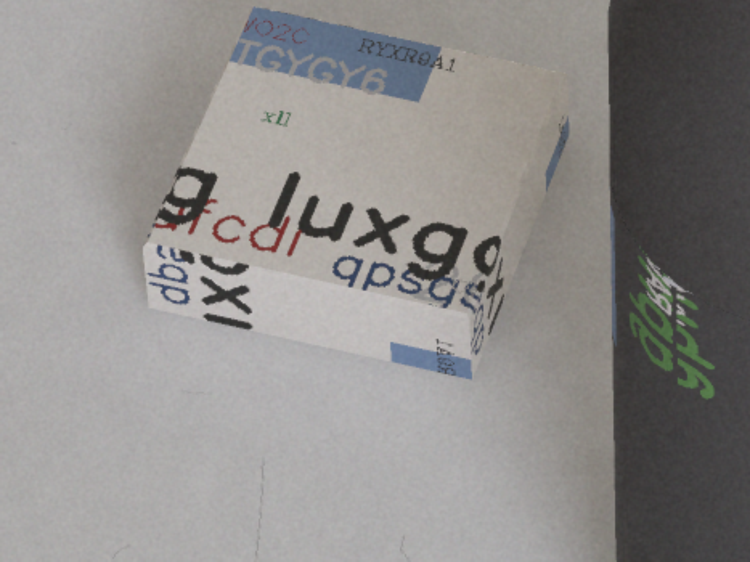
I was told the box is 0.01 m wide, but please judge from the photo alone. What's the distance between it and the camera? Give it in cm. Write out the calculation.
Real span ≈ 7.0 cm
Edges: (185, 152), (530, 229)
Apparent span = sqrt((530 - 185)^2 + (229 - 152)^2) = 353 px
Focal length ≈ 6190 px
Distance = focal length * real span / apparent span = 6190 * 7.0 / 353 = 122.7 cm
